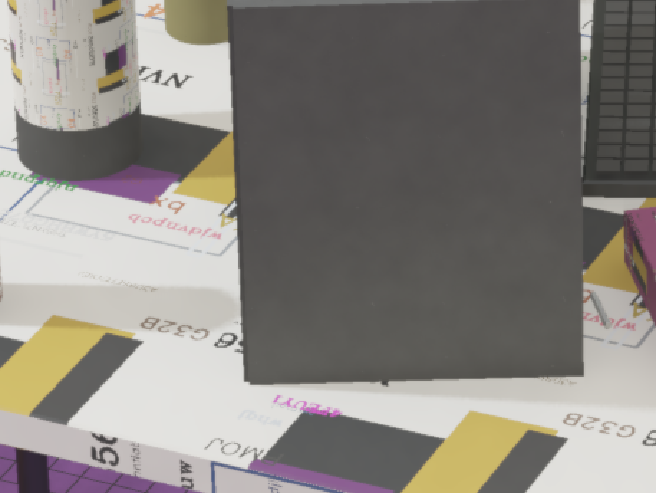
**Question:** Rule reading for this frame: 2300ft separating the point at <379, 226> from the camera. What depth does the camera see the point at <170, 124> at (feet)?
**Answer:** Roughly 12.8ft.

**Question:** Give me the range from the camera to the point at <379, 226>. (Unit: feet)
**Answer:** 2300ft can't be right. It looks like about 11.6ft.

